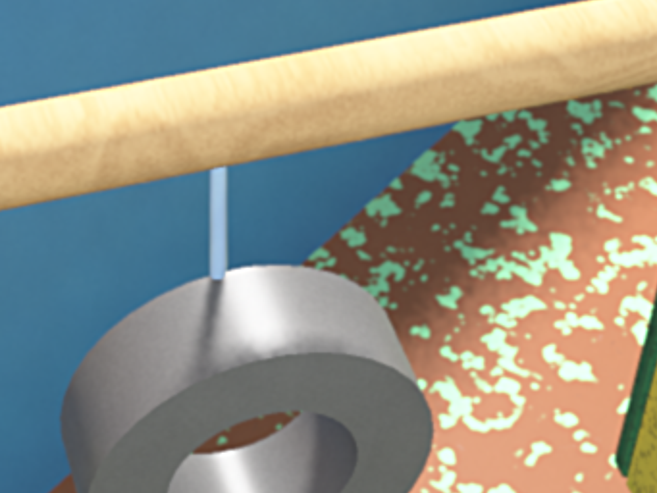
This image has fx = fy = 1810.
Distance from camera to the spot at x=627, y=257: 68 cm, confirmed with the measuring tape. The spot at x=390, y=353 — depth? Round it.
~23 cm

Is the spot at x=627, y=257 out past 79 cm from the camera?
no

